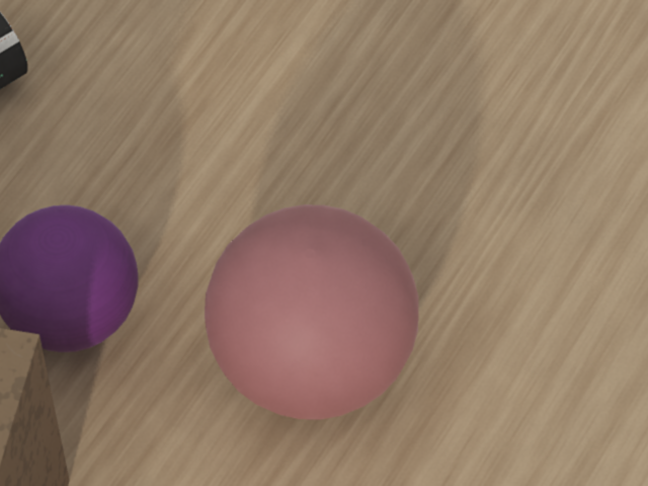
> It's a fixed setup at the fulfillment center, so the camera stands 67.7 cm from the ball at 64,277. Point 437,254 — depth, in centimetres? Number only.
72.3
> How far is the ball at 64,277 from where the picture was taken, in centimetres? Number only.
67.7
